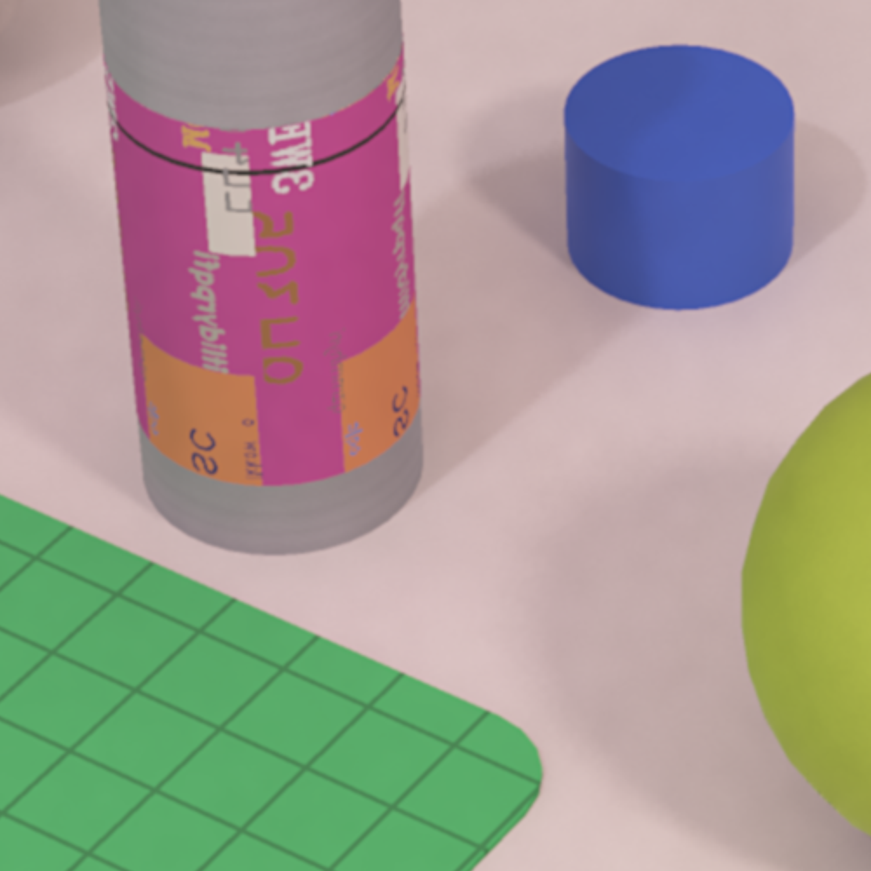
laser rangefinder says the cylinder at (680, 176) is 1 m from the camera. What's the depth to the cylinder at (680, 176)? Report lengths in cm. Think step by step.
Depth = 100.0 cm, as given
Answer: 100.0 cm
